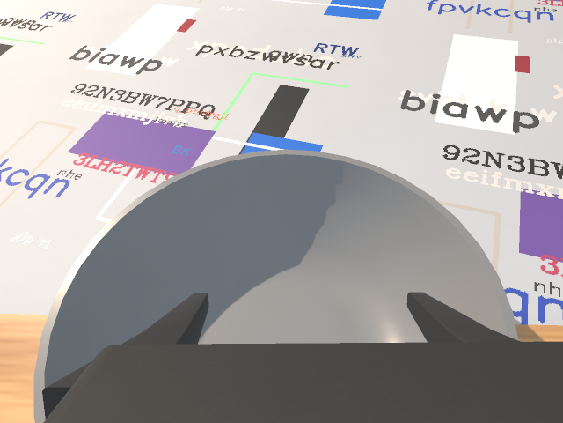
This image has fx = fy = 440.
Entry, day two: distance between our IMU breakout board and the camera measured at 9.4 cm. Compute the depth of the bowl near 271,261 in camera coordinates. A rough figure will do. about 19 cm
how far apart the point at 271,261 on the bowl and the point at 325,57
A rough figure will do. about 17 cm
